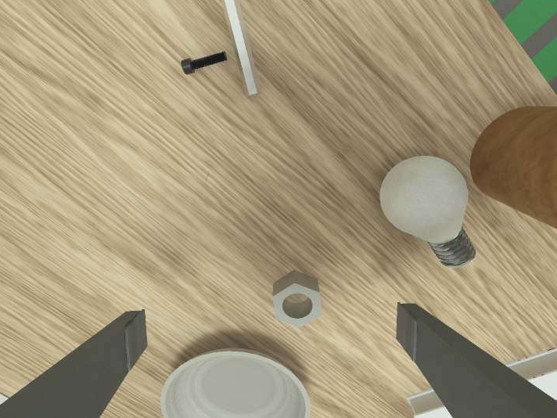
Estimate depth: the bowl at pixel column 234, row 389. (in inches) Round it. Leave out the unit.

8

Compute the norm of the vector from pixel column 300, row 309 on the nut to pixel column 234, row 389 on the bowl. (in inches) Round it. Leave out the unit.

3

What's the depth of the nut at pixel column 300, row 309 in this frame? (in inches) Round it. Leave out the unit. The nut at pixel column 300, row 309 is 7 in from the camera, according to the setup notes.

7

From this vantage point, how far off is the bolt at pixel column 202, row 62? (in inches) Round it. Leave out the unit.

5

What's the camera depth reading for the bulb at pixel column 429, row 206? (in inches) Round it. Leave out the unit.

5

